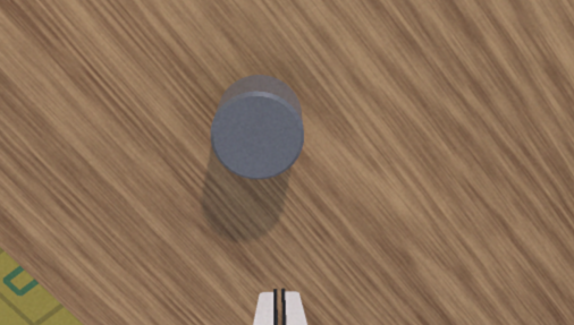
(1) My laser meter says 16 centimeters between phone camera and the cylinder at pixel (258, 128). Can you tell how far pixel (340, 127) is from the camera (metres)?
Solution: 0.182 meters.
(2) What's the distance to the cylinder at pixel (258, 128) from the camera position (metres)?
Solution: 0.16 meters.
